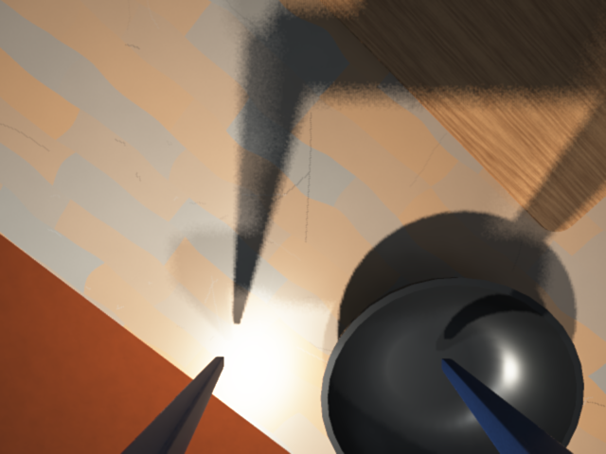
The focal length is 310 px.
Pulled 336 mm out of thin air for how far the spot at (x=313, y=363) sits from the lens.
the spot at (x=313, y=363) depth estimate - 162 mm.
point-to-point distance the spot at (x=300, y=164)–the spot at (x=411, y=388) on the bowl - 126 mm.
